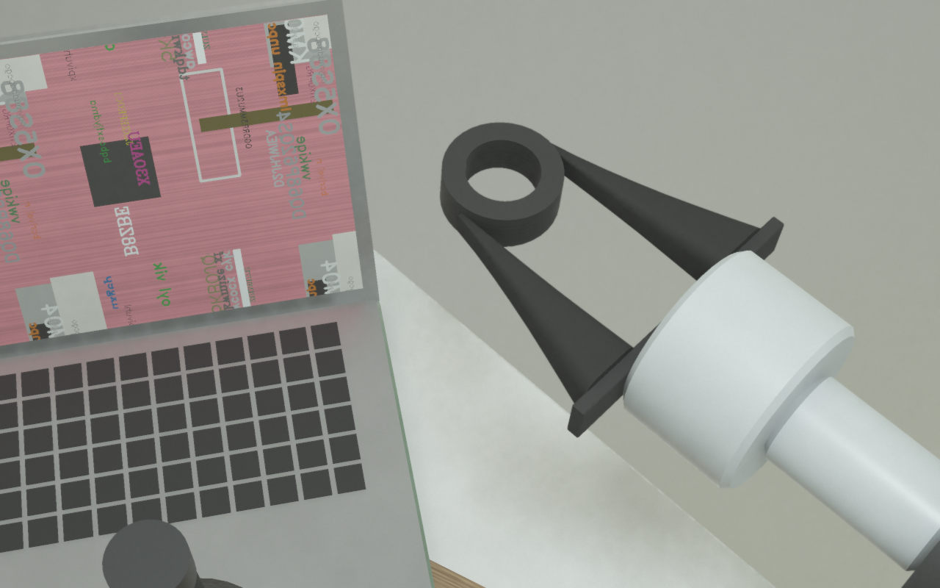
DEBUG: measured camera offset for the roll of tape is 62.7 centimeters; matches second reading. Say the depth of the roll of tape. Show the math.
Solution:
Depth = 62.7 cm (your figure)
No estimate is needed, so the answer is 62.7 cm.
